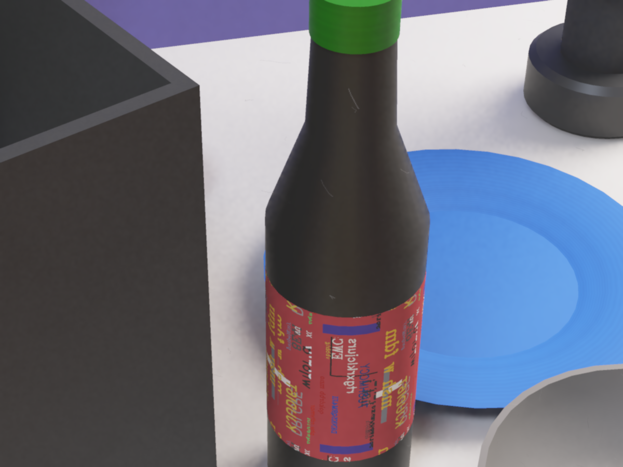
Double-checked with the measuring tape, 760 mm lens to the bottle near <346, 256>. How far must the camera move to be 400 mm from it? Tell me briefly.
That comes to 360 mm.

